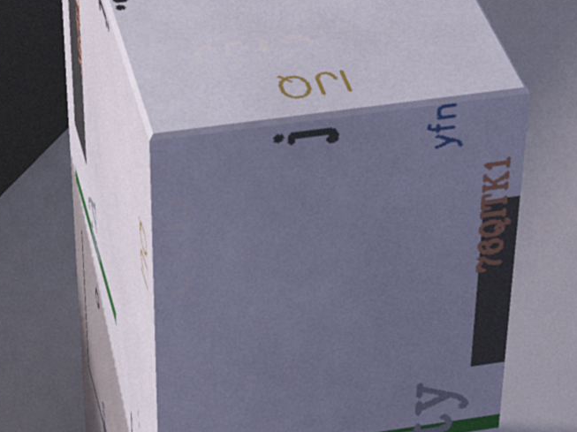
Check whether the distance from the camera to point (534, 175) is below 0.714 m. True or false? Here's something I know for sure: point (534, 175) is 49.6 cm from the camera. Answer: true
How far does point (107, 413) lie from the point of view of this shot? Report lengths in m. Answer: 0.383 m from the camera.
